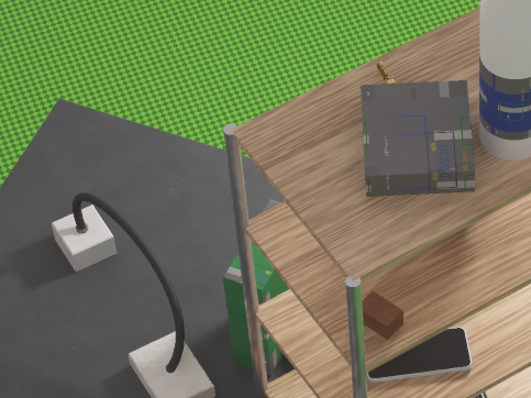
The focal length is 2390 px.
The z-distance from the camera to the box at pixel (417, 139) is 9.9 ft.
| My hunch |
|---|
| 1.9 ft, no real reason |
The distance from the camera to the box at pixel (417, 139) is 9.9 ft.
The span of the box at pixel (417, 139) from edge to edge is 0.4 ft.
